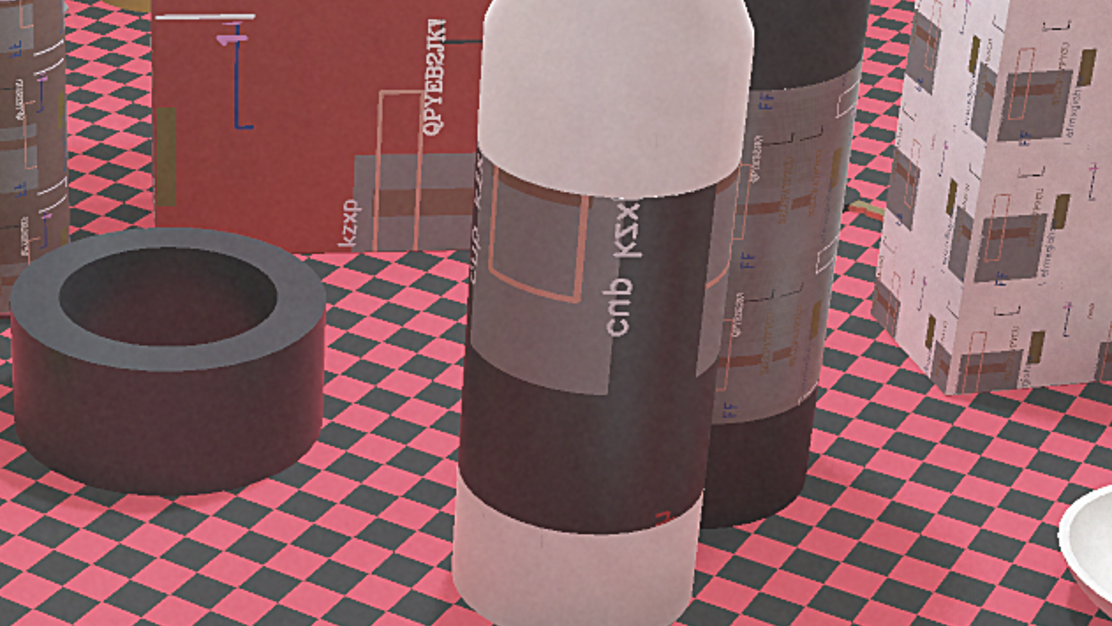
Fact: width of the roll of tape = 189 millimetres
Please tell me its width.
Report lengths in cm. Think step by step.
Actual span ~ 18.9 cm (your figure)
Answer: 18.9 cm
